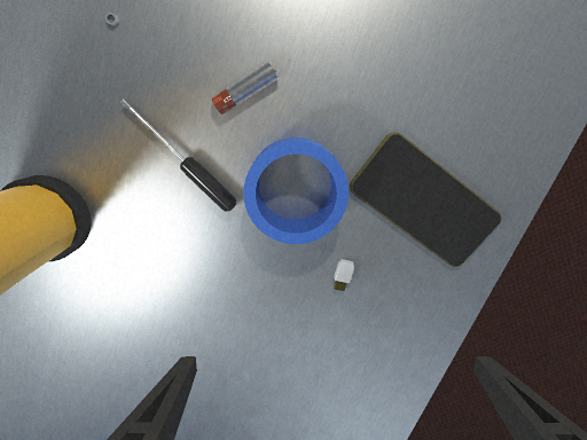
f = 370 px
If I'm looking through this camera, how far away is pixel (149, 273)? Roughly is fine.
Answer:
42 cm
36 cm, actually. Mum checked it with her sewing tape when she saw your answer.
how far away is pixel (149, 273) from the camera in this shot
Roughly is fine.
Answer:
36 cm
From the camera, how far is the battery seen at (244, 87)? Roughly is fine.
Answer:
30 cm
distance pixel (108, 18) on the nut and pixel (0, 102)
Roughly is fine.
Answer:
12 cm
